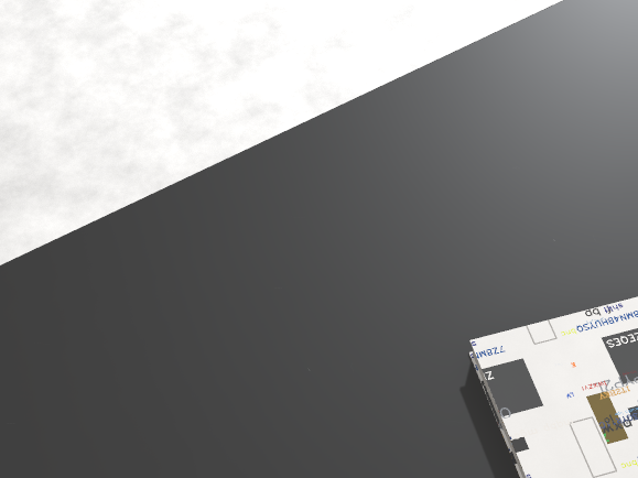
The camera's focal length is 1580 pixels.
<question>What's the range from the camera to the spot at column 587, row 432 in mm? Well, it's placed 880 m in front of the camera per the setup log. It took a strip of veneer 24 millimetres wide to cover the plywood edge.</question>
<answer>Roughly 881 millimetres. The 880 m figure must have the wrong number or unit.</answer>
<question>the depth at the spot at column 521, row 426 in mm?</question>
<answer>885 millimetres</answer>
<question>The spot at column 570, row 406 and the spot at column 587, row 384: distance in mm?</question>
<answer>18 millimetres</answer>
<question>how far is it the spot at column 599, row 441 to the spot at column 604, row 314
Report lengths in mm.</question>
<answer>87 millimetres</answer>
